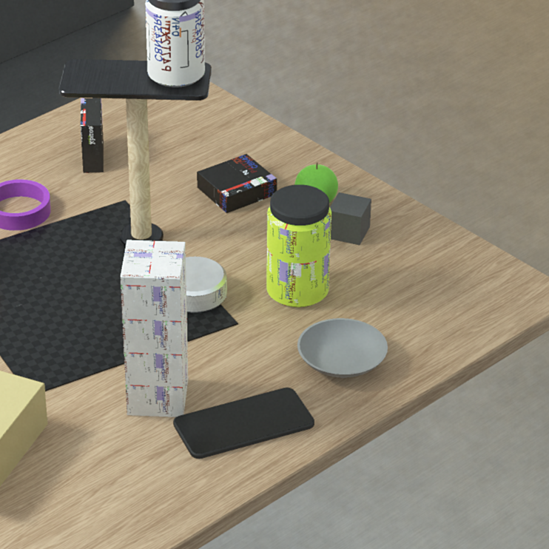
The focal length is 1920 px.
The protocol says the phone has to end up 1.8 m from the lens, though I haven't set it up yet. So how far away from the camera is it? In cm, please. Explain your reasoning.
True span ≈ 15.9 cm
Opposite edges: (181, 439), (304, 406)
Span in the image = √((304 − 181)² + (439 − 406)²) = 127 px
Depth = focal length × true span / span in the image = 1920 × 15.9 / 127 = 240.4 cm
